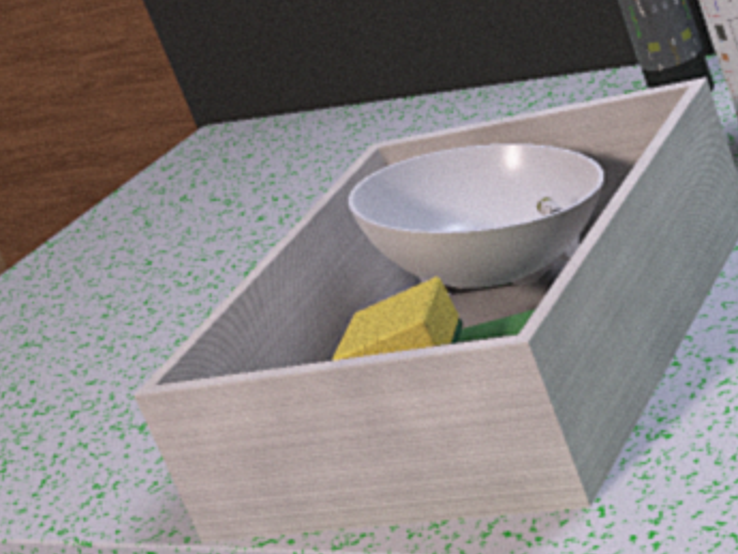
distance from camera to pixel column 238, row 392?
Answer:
1.33 metres.
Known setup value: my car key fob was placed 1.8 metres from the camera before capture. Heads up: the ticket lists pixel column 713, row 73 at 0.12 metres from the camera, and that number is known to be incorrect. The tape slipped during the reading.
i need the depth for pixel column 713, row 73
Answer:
1.9 metres.
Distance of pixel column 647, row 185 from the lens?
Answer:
1.4 metres.
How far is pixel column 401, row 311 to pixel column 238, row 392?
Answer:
0.13 metres.
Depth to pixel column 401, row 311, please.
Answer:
1.37 metres.
